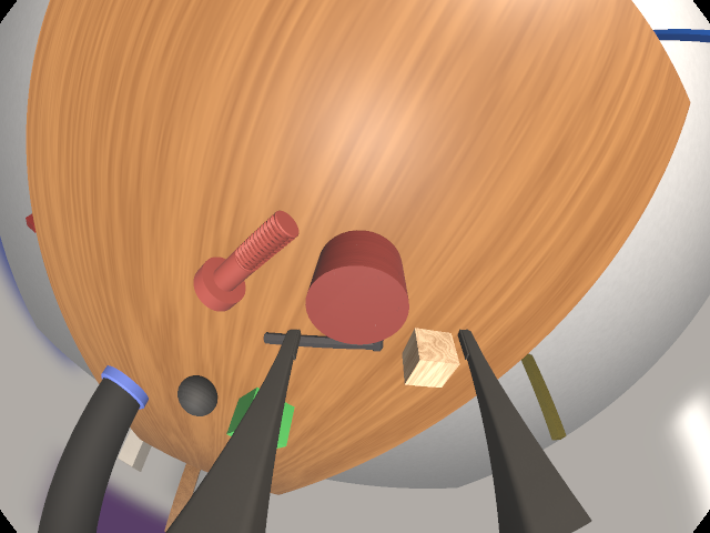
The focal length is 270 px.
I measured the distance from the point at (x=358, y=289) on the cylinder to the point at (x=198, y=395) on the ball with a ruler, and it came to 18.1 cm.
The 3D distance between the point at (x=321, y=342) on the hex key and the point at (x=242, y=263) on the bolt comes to 7.1 cm.
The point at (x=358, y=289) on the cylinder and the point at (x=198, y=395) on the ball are 18.1 cm apart.
